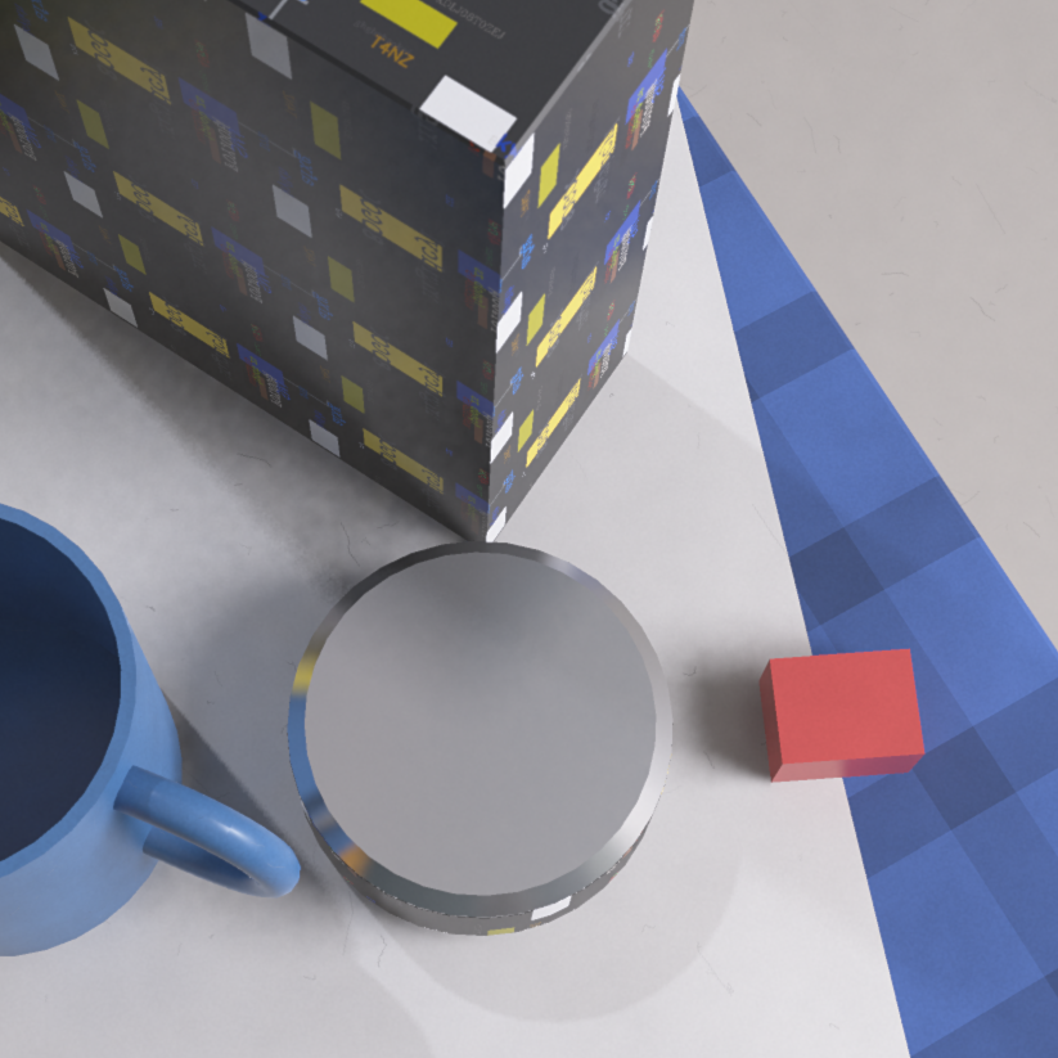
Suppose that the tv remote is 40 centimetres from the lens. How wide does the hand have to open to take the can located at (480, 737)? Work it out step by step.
Depth ≈ 50.3 cm
Endpoints: (300, 664), (653, 809)
Apparent span = sqrt((653 - 300)^2 + (809 - 664)^2) = 382 px
Focal length ≈ 2300 px
Real span = depth * apparent span / focal length = 50.3 * 382 / 2300 = 8.4 cm
